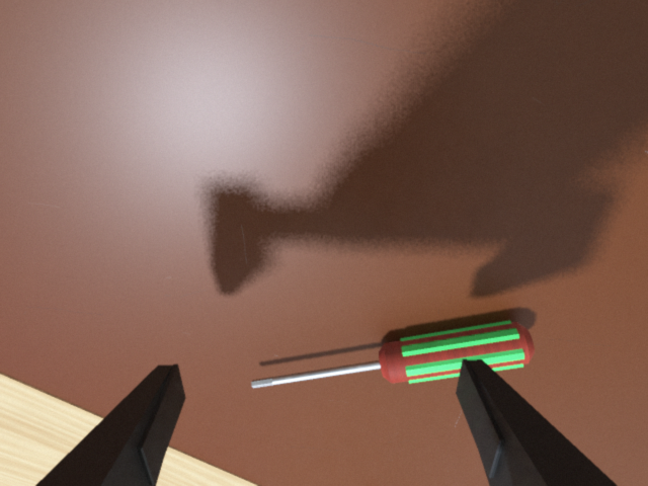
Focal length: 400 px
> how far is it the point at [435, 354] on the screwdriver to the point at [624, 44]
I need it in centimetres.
11.4 cm
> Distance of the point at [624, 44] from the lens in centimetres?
10 cm
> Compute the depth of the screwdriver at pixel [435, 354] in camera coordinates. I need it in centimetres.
15.6 cm
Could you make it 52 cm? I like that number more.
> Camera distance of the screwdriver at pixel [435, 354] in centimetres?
15.6 cm
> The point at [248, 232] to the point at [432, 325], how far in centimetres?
8.6 cm
